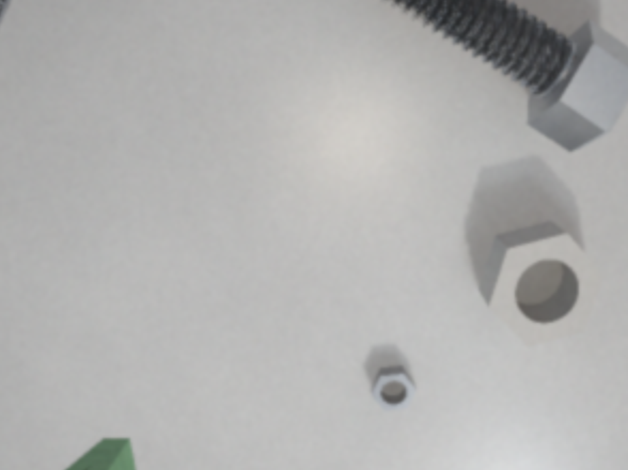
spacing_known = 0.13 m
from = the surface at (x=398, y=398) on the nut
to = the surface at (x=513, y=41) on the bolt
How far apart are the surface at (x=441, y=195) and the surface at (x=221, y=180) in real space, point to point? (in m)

0.073 m

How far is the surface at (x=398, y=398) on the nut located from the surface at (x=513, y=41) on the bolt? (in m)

0.13 m

